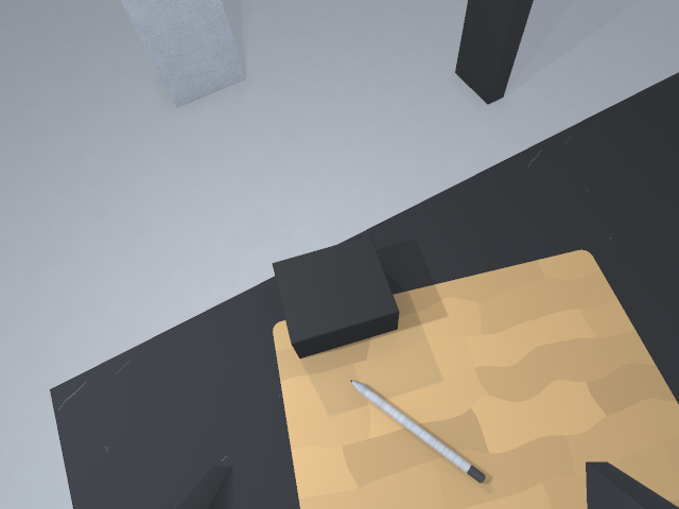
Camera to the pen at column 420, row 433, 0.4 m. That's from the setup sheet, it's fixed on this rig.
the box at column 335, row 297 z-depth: 0.423 m
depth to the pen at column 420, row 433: 0.4 m
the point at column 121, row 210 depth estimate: 1.624 m
